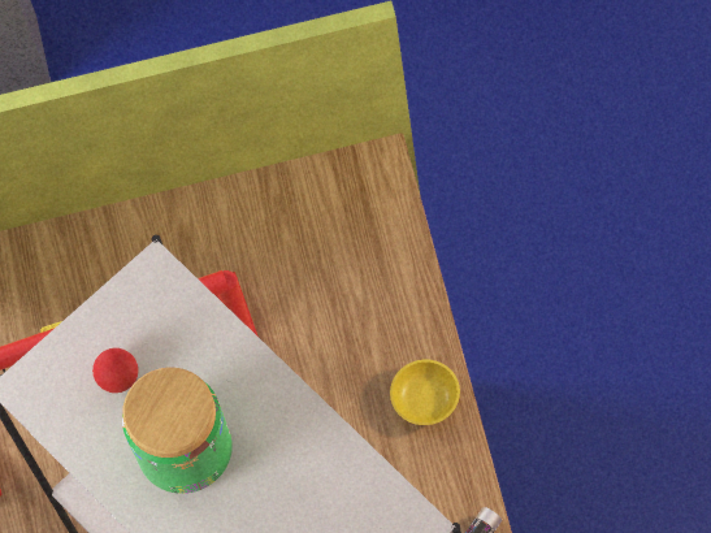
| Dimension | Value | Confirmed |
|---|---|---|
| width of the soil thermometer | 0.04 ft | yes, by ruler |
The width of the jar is 0.3 ft.
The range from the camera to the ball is 7.7 ft.
